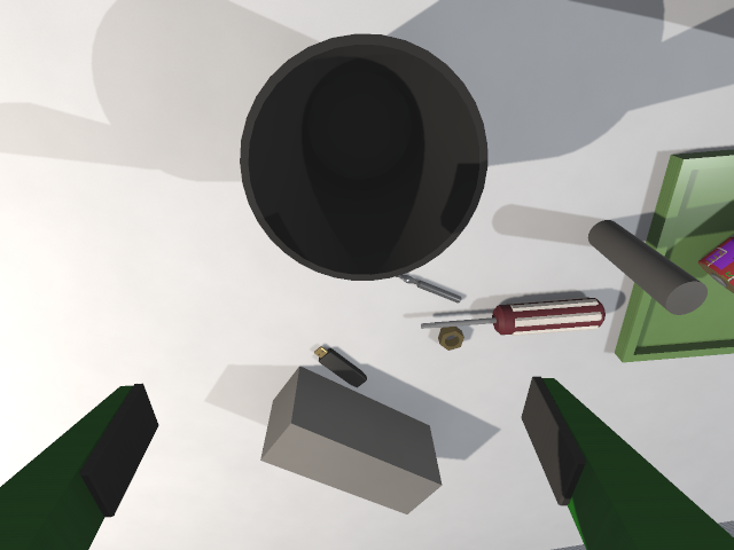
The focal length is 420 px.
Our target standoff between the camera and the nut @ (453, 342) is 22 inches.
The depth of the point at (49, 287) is 11 inches.
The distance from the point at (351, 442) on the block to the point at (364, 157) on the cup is 8 inches.
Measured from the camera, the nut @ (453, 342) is 12 inches away.
